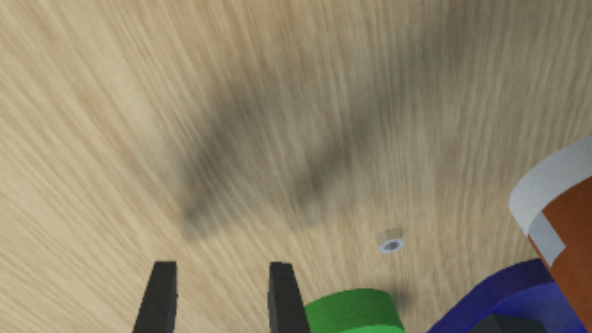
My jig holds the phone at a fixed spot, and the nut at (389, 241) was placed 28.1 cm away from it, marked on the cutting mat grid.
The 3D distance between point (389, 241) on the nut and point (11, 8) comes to 20.7 cm.
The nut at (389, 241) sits 28.1 cm from the camera.
